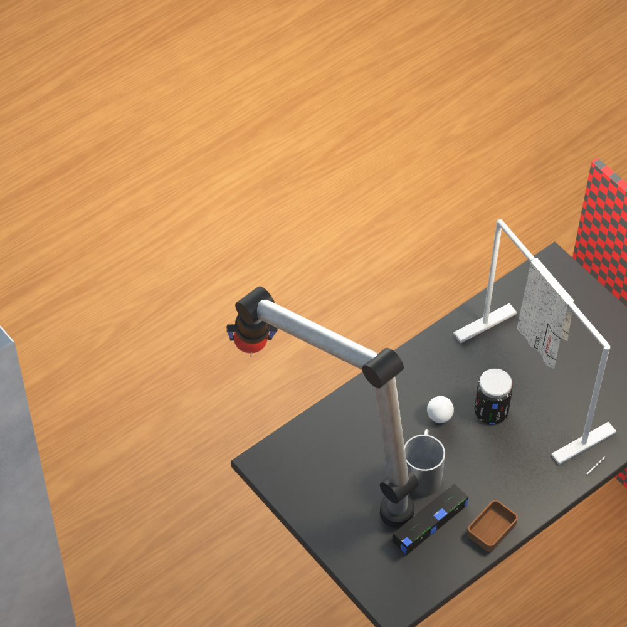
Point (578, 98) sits 5.99 m from the camera.
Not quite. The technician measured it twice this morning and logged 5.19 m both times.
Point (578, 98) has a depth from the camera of 5.19 m.
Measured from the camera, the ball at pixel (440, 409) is 3.67 m away.
